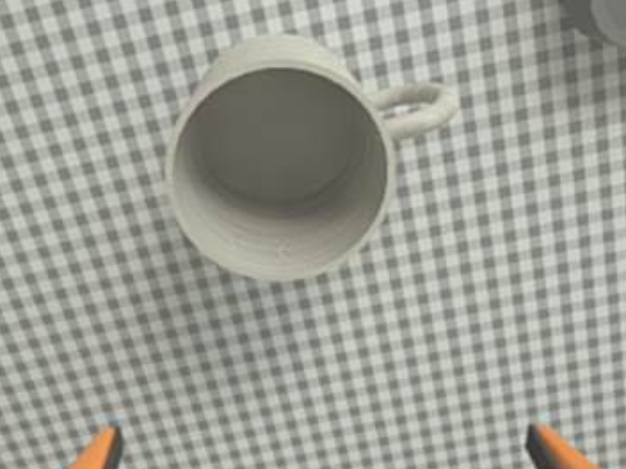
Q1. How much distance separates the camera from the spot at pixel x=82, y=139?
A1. About 360 millimetres

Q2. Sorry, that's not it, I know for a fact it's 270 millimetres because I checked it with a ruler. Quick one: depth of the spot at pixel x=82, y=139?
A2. 270 millimetres

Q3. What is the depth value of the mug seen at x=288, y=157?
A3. About 275 millimetres

